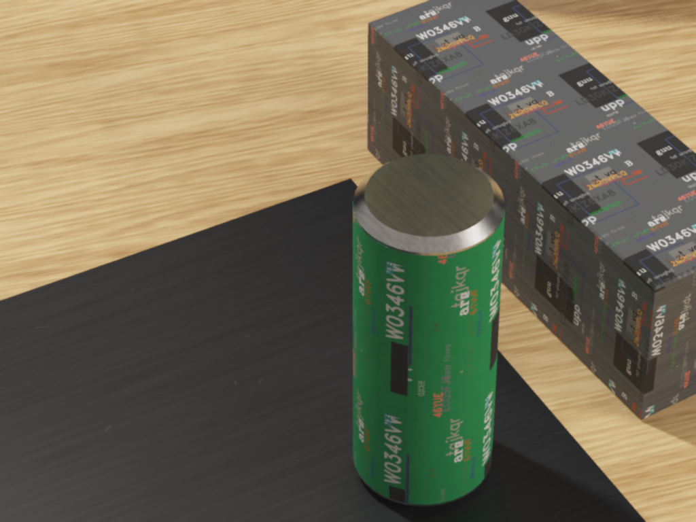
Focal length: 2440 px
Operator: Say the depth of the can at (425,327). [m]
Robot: 0.853 m.
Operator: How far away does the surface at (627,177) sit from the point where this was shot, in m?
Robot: 0.956 m.
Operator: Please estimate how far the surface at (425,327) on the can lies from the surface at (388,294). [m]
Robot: 0.018 m.
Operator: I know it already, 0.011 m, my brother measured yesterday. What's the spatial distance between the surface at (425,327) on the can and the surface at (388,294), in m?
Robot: 0.011 m.
